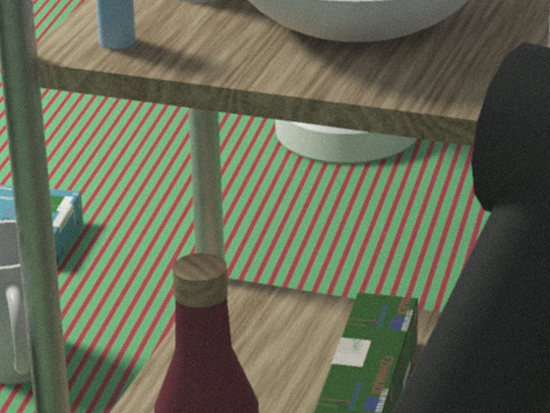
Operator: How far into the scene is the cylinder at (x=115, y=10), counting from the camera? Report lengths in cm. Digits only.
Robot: 110.3
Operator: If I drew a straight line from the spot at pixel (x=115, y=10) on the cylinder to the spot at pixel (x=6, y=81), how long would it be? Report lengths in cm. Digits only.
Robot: 7.4
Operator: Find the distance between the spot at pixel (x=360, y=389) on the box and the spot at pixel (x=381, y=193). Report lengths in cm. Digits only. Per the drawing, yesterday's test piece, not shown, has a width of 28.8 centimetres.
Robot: 37.3
